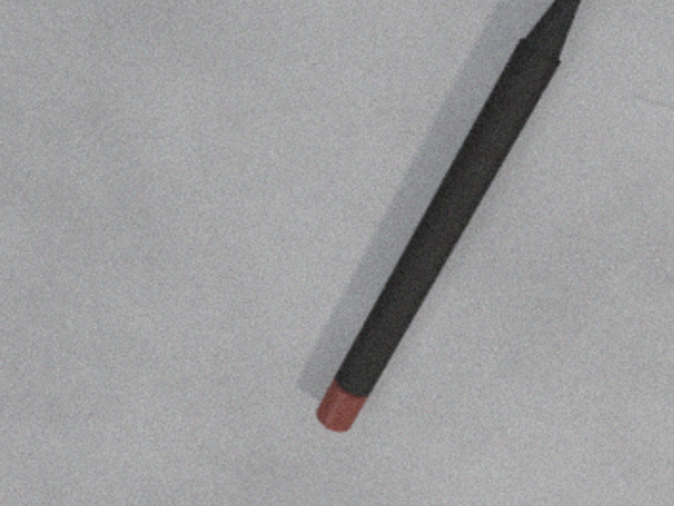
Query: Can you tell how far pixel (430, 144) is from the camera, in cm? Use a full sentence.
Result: Pixel (430, 144) has a depth from the camera of 25 centimeters.
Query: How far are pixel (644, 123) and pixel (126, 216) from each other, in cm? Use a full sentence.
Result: The straight-line distance between pixel (644, 123) and pixel (126, 216) is 13 centimeters.
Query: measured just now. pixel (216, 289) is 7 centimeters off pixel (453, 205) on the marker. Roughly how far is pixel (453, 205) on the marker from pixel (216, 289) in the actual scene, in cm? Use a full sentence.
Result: Taking depth into account, pixel (453, 205) on the marker and pixel (216, 289) are 7 centimeters apart.
